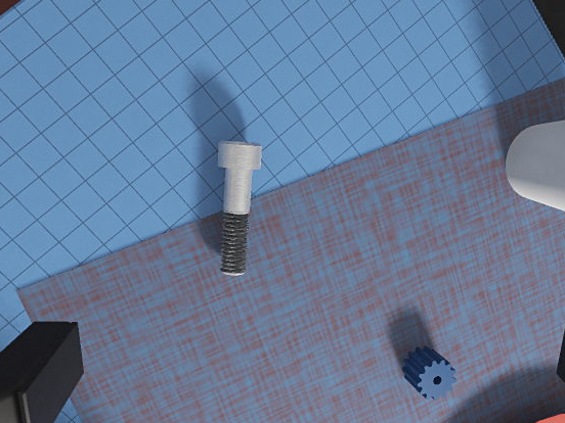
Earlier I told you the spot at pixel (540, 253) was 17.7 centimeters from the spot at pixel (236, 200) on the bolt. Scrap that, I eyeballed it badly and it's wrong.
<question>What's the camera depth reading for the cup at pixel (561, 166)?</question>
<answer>Its depth is about 28.2 centimeters.</answer>
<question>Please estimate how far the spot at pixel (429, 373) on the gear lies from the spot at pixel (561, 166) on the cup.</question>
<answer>Looks like 15.3 centimeters.</answer>
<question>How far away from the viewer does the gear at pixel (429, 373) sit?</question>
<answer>The gear at pixel (429, 373) sits about 32.2 centimeters away.</answer>
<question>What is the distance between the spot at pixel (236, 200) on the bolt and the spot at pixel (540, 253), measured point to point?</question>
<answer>About 23 centimeters.</answer>
